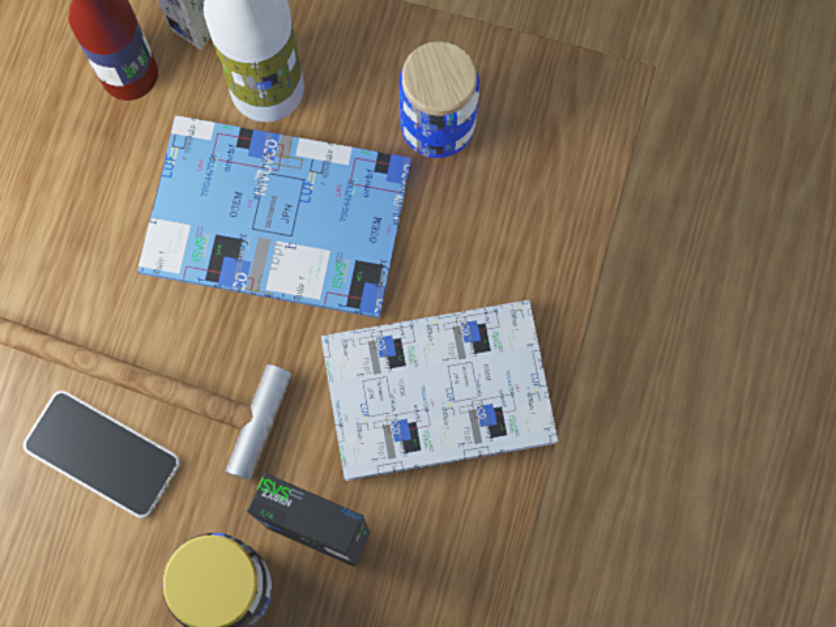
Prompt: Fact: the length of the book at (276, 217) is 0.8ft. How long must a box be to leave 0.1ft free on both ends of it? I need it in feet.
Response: 1ft

